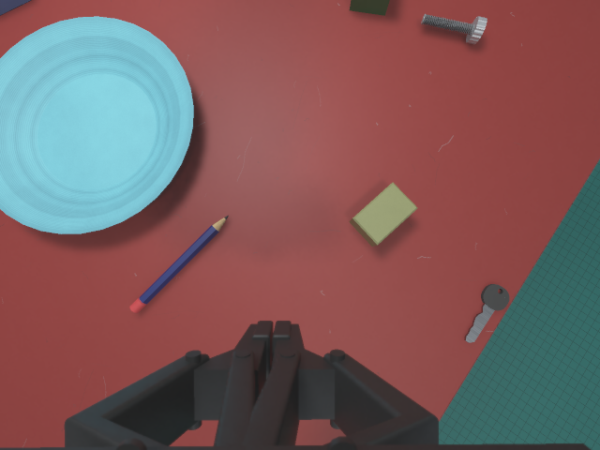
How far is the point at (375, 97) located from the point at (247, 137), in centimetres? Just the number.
11.6
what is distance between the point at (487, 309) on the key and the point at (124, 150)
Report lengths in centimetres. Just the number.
32.5
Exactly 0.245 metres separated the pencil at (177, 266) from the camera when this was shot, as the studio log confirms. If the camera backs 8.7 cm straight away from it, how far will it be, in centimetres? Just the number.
33.2
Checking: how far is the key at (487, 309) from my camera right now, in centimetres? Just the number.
23.9
